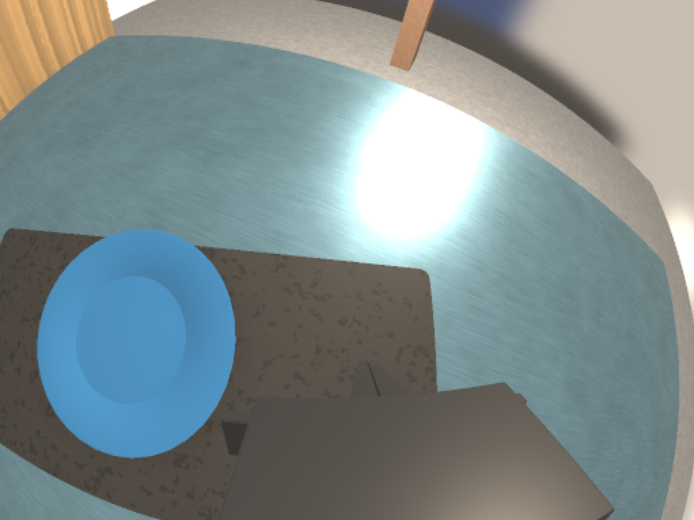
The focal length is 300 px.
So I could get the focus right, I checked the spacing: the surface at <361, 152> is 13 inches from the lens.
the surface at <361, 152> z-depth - 13 inches.
